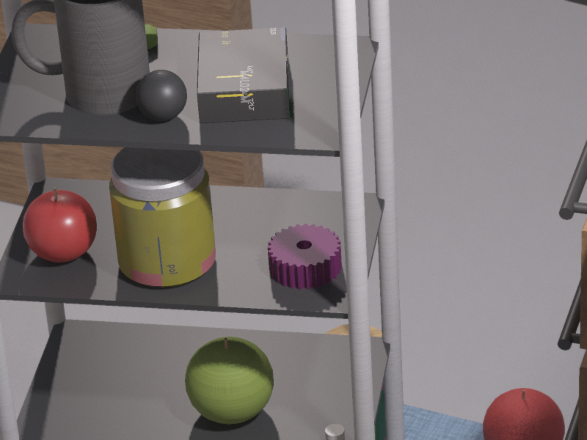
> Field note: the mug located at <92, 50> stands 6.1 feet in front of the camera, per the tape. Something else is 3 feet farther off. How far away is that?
9.1 feet
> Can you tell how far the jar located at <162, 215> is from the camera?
6.3 feet
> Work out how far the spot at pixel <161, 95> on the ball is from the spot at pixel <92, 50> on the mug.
0.2 feet
